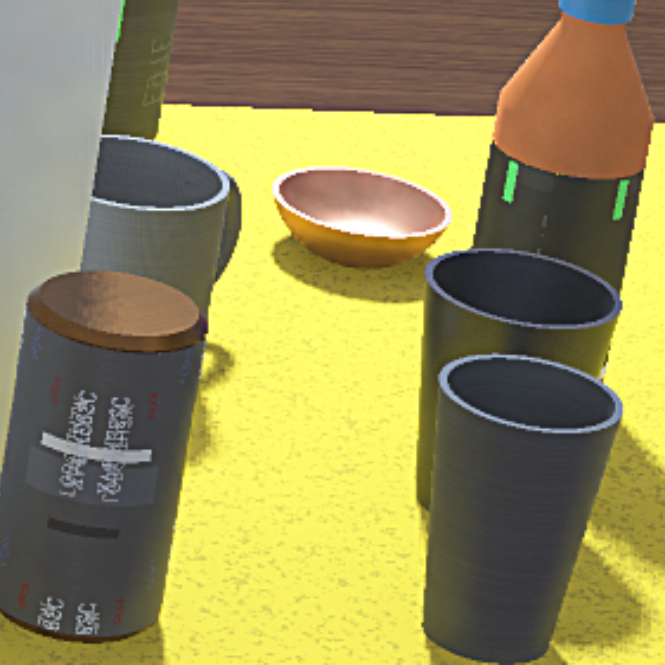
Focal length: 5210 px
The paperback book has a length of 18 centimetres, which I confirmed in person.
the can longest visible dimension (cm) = 13
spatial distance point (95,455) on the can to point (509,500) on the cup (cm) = 15
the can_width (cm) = 6
